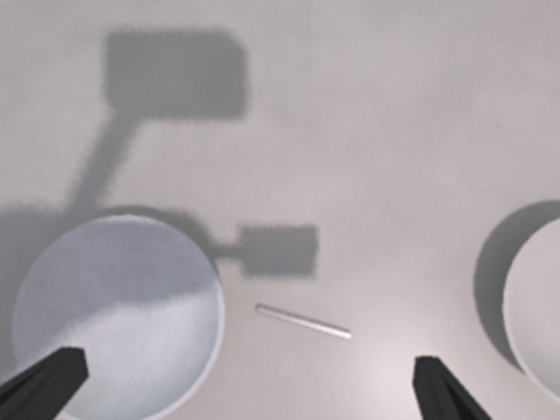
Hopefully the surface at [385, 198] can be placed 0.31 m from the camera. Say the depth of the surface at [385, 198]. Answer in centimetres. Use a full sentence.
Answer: The scene depth at the surface at [385, 198] is 23.3 centimeters.
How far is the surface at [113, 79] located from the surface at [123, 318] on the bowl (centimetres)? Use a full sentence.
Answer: The straight-line distance between the surface at [123, 318] on the bowl and the surface at [113, 79] is 15.1 centimeters.
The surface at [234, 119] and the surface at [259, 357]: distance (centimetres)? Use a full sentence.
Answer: As the crow flies, the surface at [234, 119] to the surface at [259, 357] is 14.8 centimeters.
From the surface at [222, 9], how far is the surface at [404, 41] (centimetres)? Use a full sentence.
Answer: The 3D distance between the surface at [222, 9] and the surface at [404, 41] comes to 12.3 centimeters.
